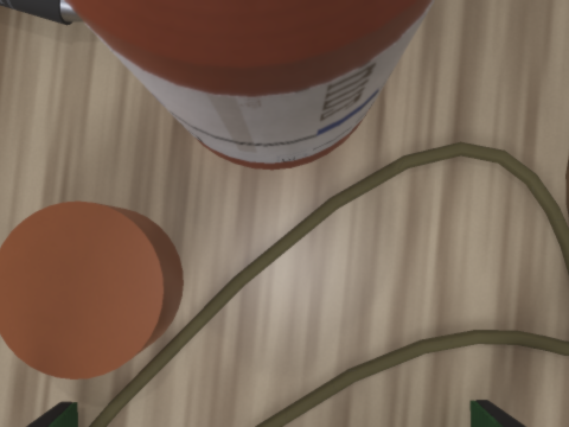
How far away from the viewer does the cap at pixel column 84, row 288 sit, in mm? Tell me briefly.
135 mm or so.
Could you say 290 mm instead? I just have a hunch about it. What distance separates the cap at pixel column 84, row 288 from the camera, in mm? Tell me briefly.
Looks like 135 mm.
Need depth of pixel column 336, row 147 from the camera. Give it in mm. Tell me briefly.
The depth is 160 mm.
